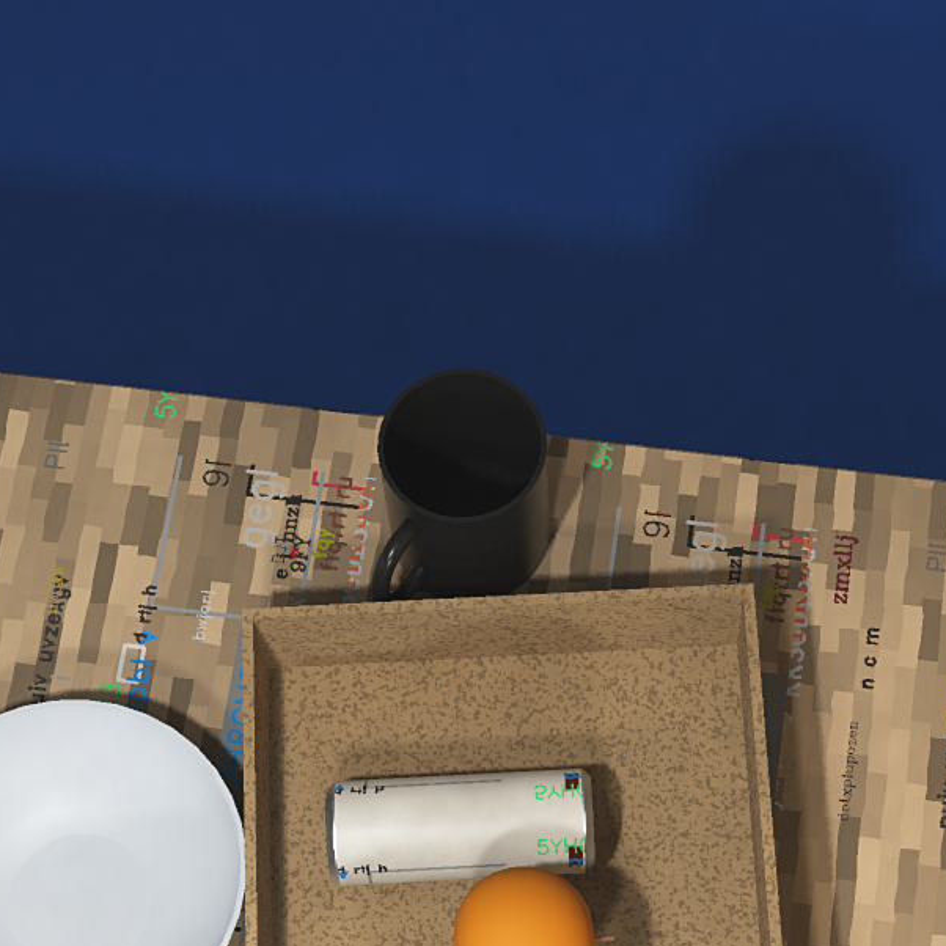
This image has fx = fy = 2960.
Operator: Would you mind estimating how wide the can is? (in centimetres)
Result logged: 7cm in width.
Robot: 7cm, as you mentioned.
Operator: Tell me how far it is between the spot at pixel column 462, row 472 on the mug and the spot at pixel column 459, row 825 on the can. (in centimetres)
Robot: I get 30cm.
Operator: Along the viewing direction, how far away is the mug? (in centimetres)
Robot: That's 216cm.
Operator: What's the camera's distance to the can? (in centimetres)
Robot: 199cm.
